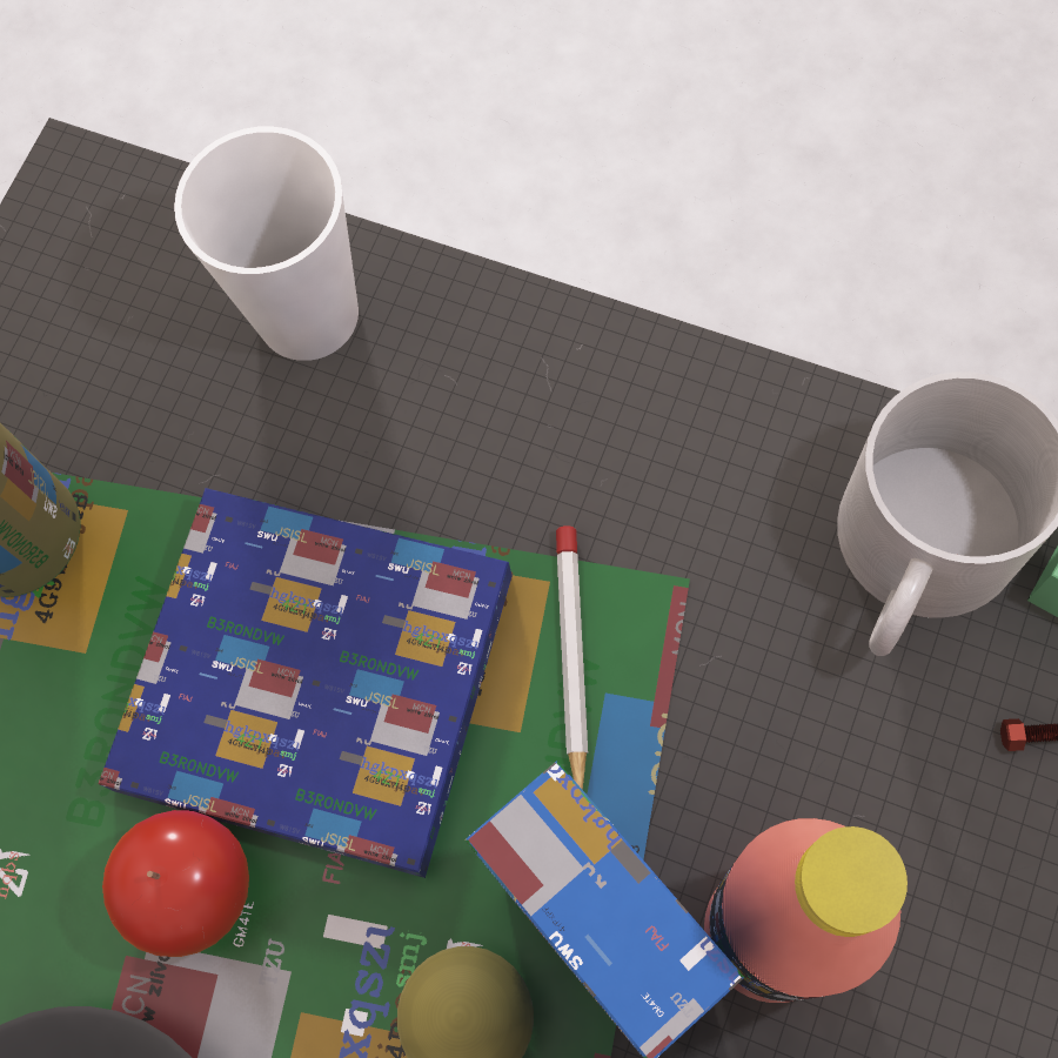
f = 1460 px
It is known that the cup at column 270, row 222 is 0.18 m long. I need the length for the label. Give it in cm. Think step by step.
True size: about 18.0 cm (as stated)
There's nothing to calculate: the length is 18.0 cm.
